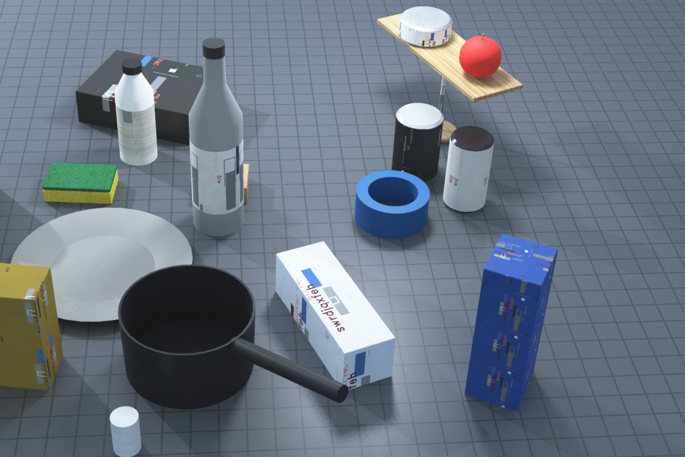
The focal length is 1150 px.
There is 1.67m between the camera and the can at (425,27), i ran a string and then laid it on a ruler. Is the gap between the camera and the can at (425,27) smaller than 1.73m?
yes
